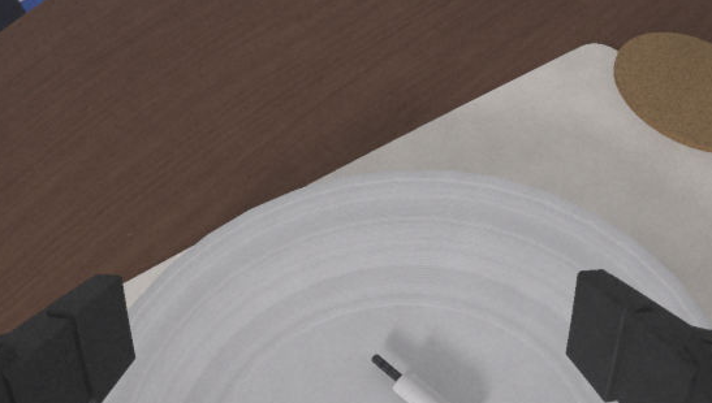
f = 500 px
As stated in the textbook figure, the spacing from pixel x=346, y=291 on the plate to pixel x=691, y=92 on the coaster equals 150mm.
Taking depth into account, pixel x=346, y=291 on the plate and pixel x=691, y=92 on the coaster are 150mm apart.
